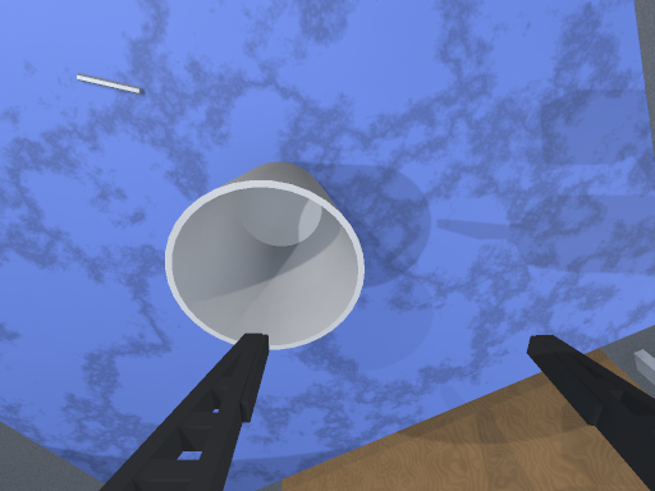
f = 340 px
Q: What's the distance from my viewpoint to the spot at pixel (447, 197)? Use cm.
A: 24.4
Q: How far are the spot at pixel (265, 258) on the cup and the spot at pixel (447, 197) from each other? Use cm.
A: 13.6
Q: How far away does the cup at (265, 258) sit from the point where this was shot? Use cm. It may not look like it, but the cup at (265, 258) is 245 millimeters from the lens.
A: 24.5
